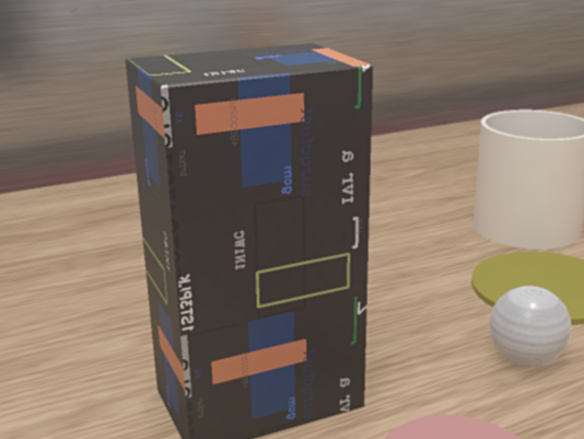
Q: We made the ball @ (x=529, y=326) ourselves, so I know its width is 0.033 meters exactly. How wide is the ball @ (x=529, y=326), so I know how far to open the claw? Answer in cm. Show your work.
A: Actual span ≈ 3.3 cm (given)
No estimate is needed, so the answer is 3.3 cm.
